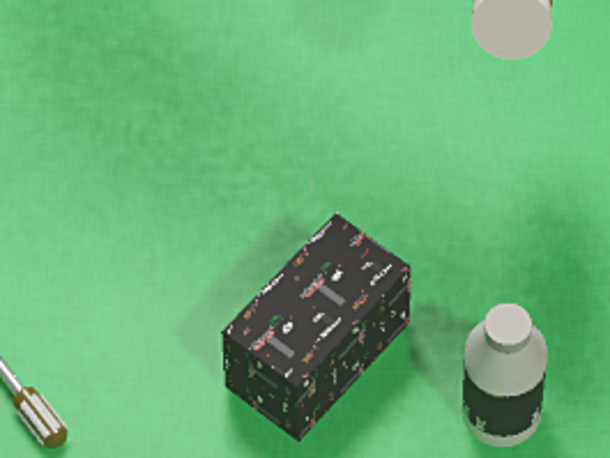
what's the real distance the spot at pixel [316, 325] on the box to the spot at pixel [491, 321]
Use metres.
0.12 m
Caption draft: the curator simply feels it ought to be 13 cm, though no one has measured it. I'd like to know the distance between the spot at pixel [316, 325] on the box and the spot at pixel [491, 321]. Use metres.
0.12 m
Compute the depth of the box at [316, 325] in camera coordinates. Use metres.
2.45 m
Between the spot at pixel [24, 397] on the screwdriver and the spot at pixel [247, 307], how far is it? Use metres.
0.17 m
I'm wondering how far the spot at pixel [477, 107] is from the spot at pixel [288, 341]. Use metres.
0.28 m
